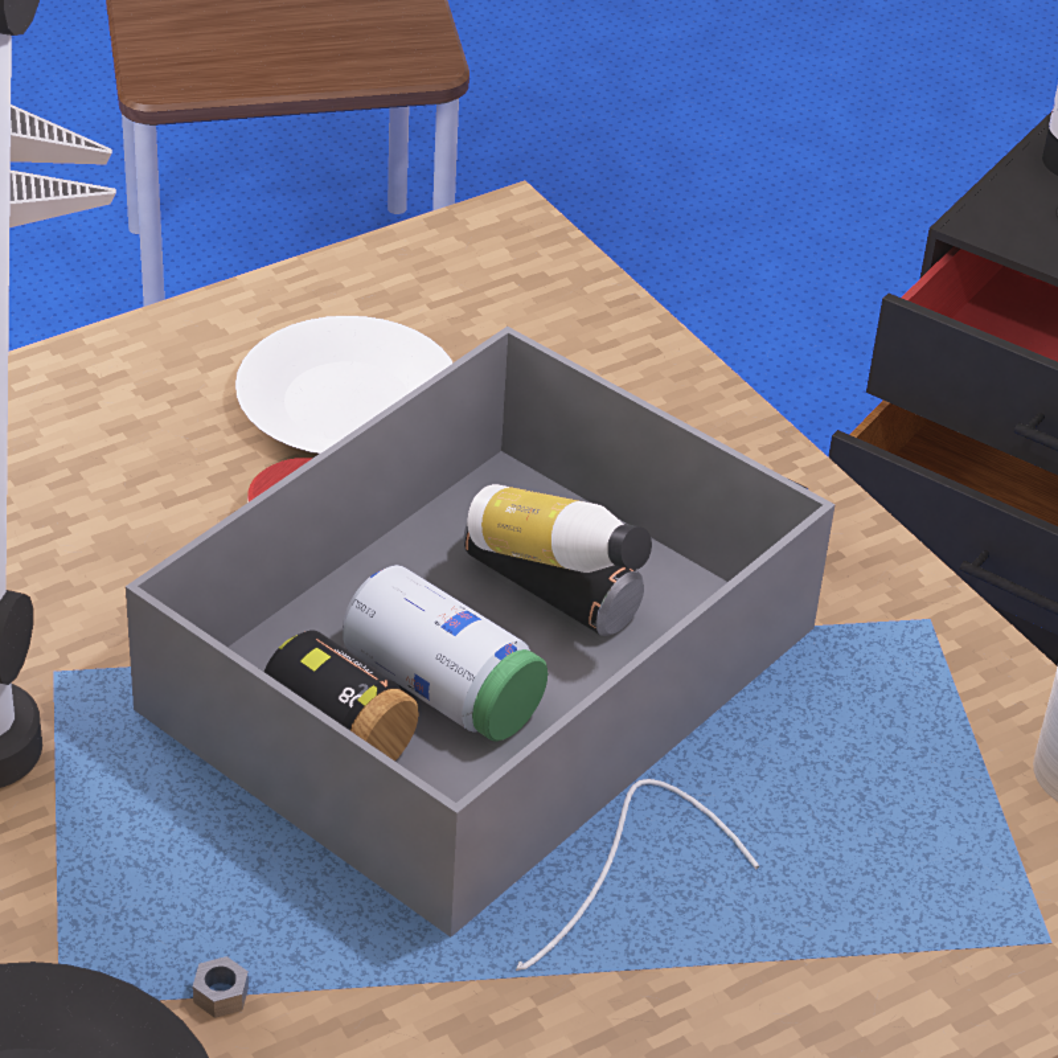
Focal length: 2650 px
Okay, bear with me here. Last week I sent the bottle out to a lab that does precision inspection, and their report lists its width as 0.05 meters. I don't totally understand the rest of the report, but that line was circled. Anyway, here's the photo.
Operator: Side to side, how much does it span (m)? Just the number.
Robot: 0.05
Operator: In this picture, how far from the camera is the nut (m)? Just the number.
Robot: 1.84
